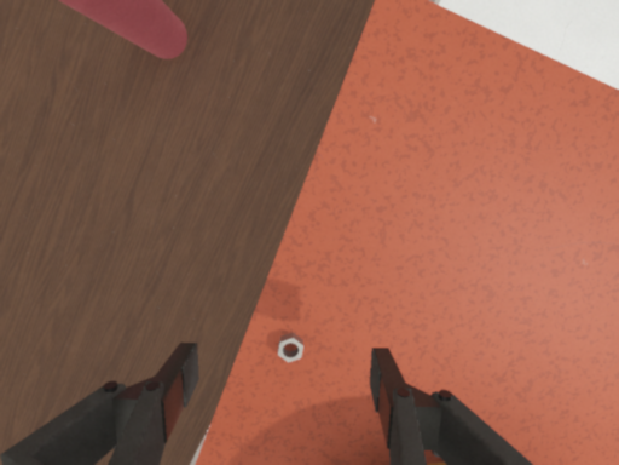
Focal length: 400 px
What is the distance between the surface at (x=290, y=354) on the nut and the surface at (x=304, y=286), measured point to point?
39mm
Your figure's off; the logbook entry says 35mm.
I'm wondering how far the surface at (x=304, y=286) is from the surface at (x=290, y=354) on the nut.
35mm
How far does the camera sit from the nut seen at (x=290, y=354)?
195mm
